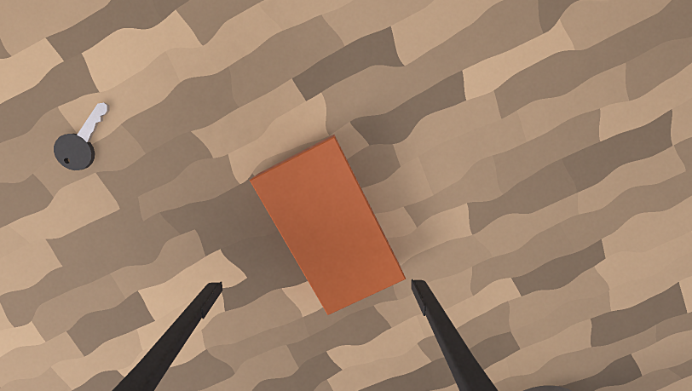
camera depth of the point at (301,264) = 9.1 in.
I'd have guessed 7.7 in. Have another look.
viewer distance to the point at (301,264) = 9.1 in.
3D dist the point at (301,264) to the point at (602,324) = 10 in.
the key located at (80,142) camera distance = 9 in.
